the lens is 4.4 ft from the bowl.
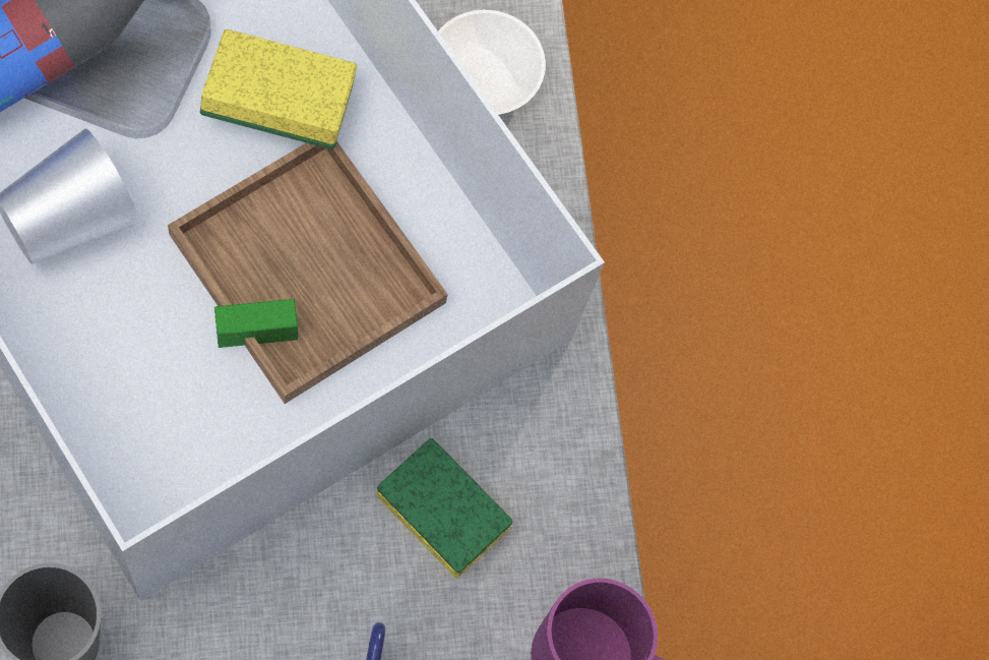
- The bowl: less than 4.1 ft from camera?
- nope
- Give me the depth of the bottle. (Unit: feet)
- Seen from the camera, the bottle lies at a depth of 4.1 ft.
